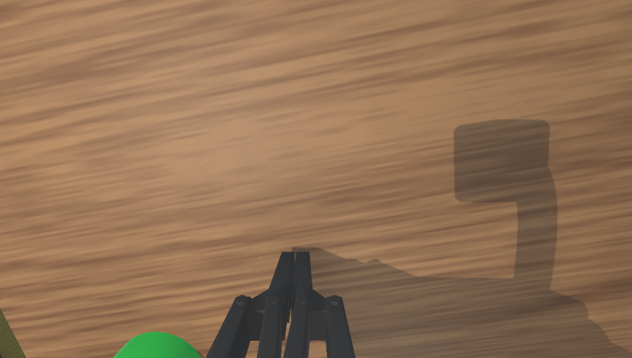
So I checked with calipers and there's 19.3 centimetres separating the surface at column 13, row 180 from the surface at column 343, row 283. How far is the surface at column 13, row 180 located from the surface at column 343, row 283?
Straight line: 19.3 centimetres.

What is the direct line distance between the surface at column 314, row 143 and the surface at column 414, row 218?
6.8 centimetres

